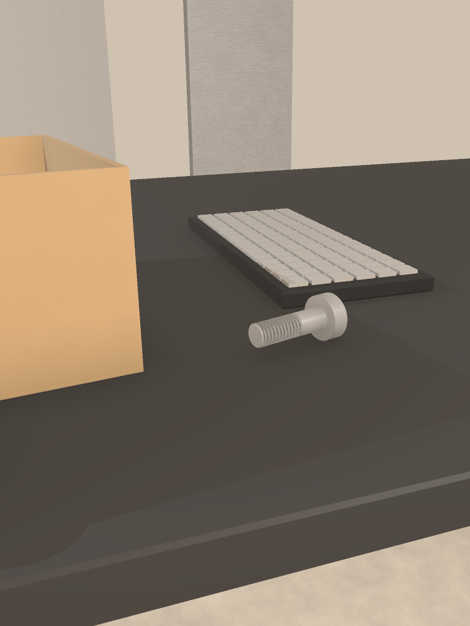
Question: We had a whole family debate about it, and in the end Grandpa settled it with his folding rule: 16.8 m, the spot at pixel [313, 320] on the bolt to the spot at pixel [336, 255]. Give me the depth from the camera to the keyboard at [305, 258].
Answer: 55.2 cm.

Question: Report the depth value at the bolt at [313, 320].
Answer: 40.5 cm.

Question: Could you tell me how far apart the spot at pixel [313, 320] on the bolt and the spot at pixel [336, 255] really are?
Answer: 16.8 m can't be right. It looks like about 16.8 cm.

